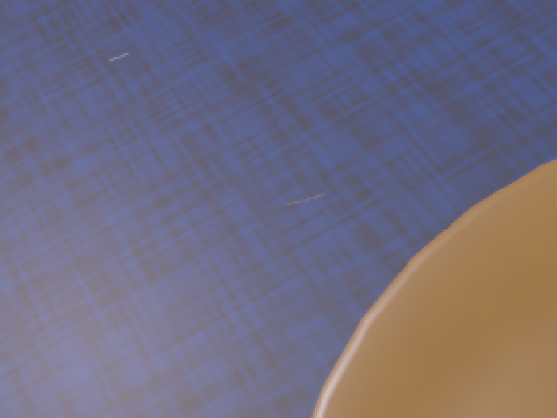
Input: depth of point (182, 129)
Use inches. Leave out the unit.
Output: 11
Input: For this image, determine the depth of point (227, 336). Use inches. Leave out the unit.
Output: 9.3
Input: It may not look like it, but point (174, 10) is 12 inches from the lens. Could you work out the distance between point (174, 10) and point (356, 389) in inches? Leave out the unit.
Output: 6.3
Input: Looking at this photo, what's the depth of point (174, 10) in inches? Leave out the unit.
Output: 12
